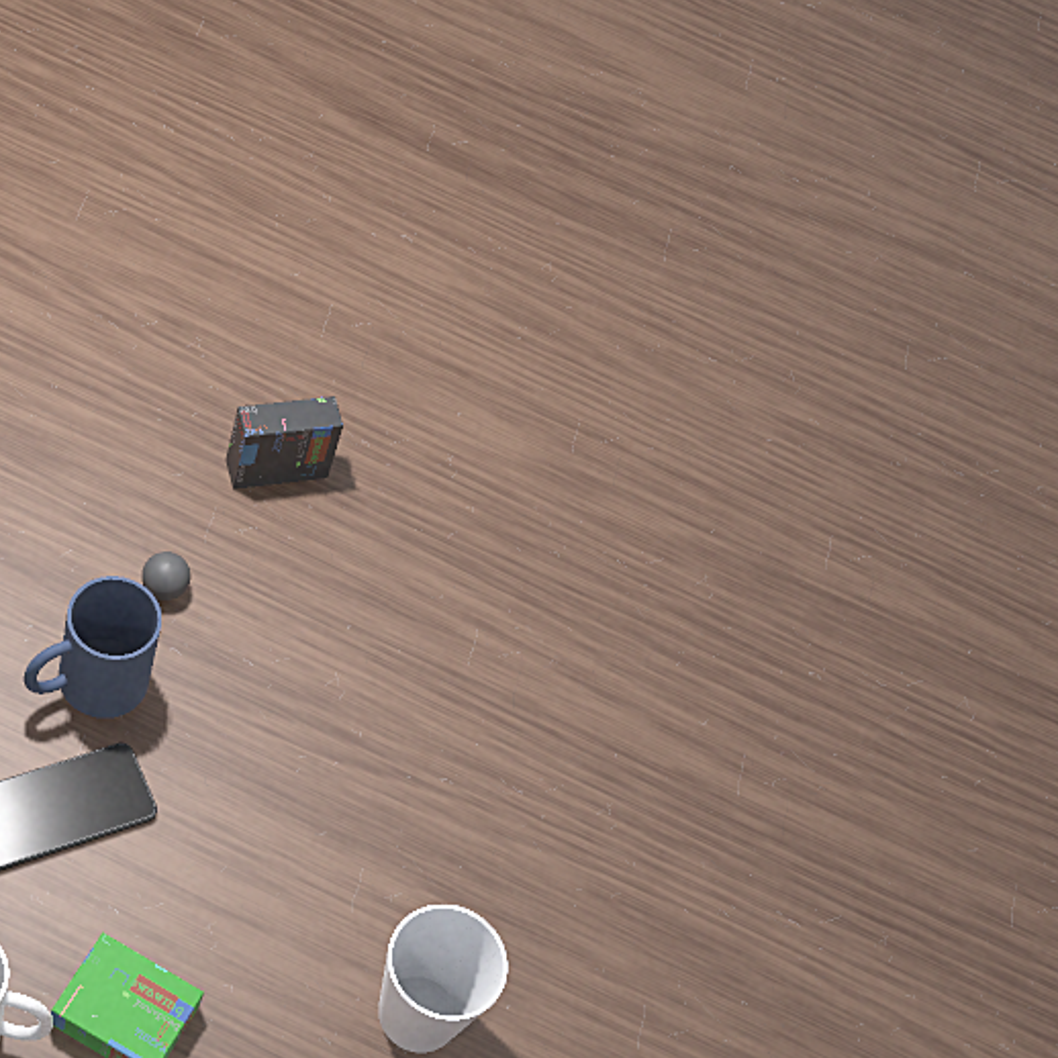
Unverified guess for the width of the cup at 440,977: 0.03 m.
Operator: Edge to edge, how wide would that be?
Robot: Roughly 0.11 m.
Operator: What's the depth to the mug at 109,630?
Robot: Roughly 1.97 m.
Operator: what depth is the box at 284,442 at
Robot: Roughly 2.02 m.
